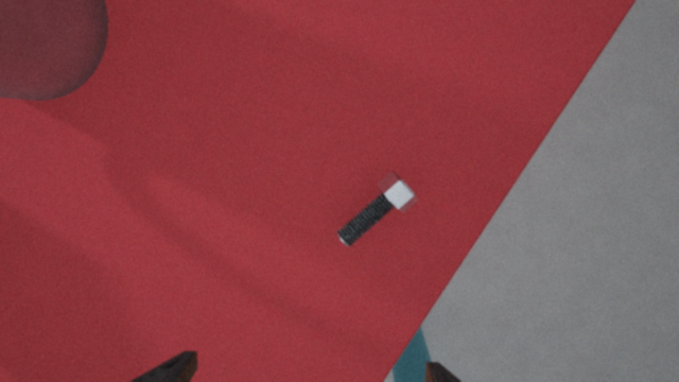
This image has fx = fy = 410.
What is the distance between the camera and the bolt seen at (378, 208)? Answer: 8.6 inches
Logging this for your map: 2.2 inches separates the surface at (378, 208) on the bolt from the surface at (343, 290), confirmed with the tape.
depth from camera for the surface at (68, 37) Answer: 7.7 inches
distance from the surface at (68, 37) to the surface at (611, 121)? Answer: 43.7 inches
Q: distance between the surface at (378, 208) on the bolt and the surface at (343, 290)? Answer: 2.2 inches
